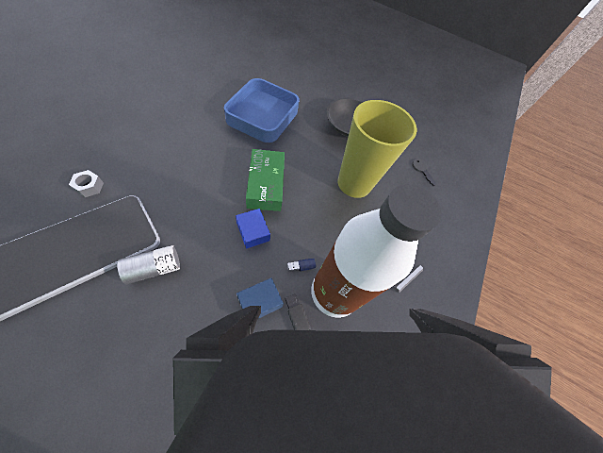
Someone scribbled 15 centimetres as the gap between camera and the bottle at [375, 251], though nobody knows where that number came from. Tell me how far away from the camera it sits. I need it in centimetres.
16.8
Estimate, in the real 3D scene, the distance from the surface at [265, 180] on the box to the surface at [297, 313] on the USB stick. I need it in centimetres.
15.9
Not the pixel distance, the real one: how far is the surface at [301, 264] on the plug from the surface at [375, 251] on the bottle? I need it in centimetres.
14.2
